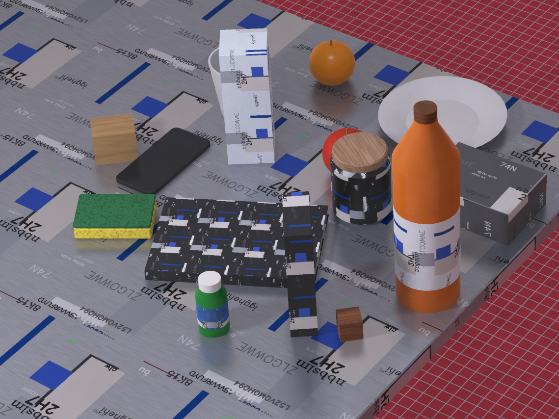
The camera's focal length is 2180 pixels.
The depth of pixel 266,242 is 3.03 m.
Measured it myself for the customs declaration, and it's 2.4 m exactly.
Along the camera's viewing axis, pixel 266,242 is 2.4 m out.
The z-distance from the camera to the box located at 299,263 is 2.23 m.
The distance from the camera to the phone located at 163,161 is 2.53 m.
